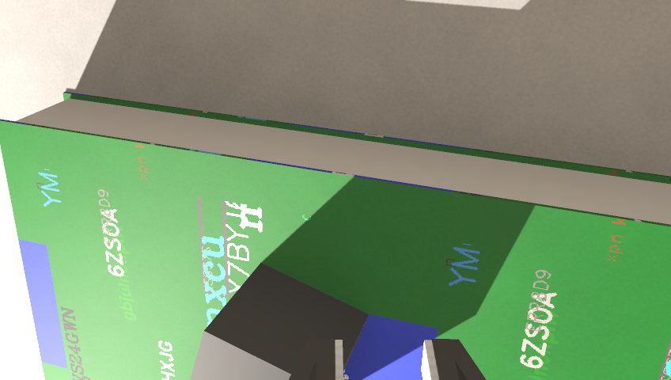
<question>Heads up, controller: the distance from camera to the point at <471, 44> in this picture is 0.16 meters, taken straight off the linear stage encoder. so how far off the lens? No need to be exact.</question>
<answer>0.16 meters</answer>
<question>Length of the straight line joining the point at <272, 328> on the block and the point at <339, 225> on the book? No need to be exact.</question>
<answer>0.03 meters</answer>
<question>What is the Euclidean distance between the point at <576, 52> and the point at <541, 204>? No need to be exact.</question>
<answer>0.04 meters</answer>
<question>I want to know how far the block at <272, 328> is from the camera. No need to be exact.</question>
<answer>0.15 meters</answer>
